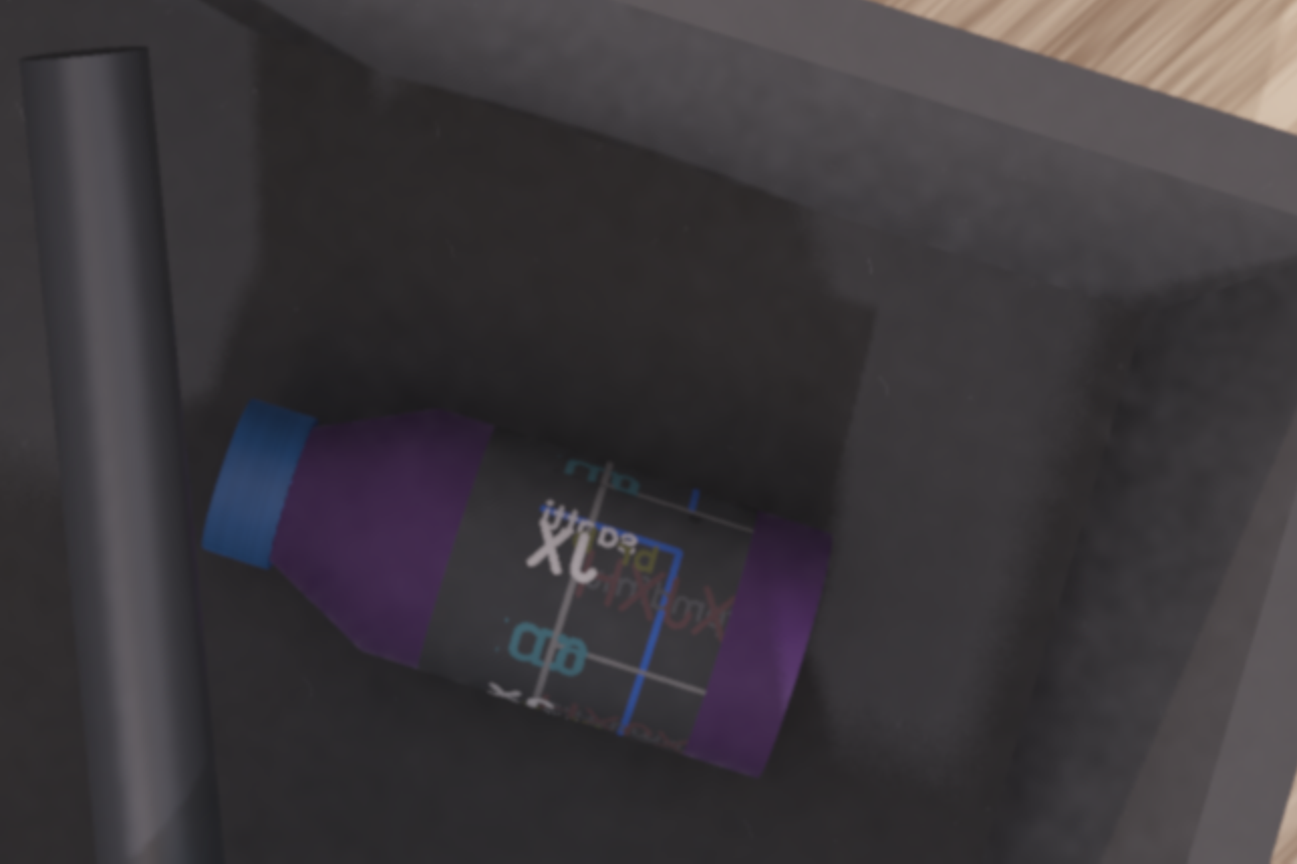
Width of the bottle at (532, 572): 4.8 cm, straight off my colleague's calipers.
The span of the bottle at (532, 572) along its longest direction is 11.5 cm.
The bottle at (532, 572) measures 4.8 cm across.
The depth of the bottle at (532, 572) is 70.1 cm.
